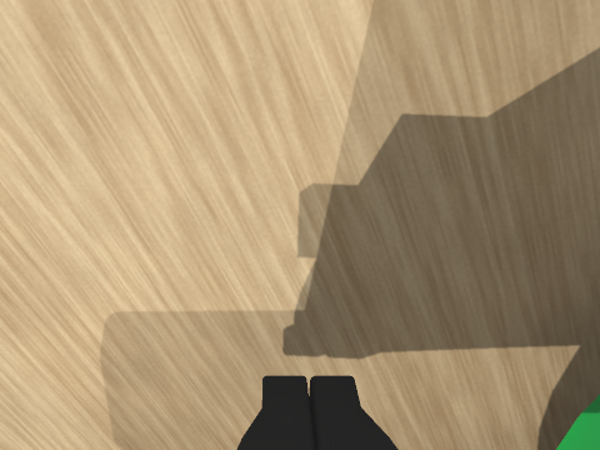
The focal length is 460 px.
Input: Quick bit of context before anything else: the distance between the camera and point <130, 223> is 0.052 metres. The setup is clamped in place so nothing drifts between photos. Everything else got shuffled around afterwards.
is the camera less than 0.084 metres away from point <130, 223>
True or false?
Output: true
